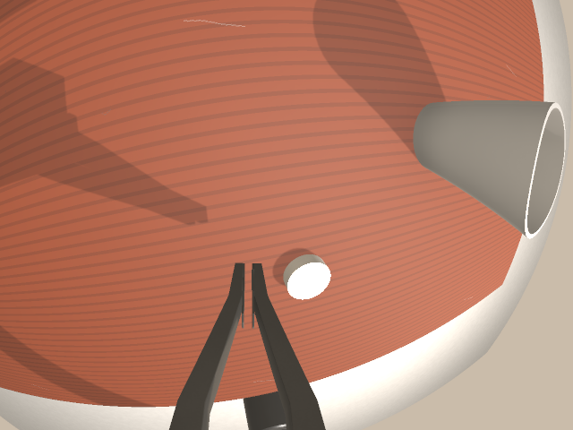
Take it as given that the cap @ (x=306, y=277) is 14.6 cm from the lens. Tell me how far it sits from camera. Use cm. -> That's 14.6 cm.
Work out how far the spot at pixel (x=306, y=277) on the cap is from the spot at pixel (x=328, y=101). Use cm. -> 9.7 cm
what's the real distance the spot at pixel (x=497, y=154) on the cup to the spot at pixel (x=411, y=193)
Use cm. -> Straight line: 7.7 cm.
